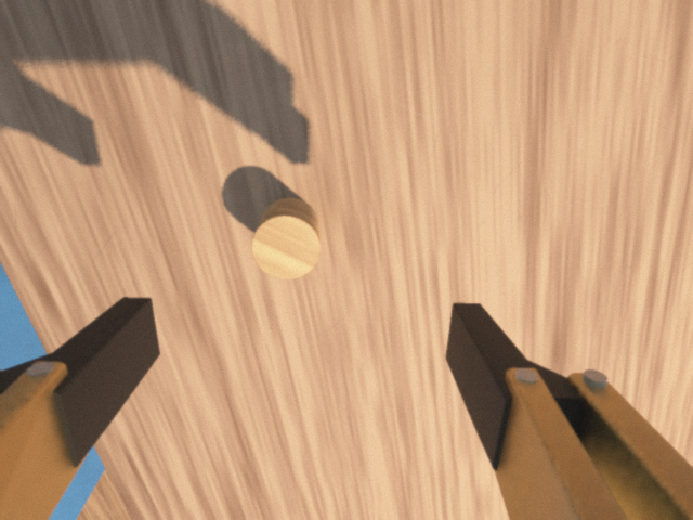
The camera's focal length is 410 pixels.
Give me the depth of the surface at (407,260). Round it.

23 cm

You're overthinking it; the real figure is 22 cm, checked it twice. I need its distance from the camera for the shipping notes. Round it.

22 cm

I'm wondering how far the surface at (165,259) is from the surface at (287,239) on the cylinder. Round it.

8 cm

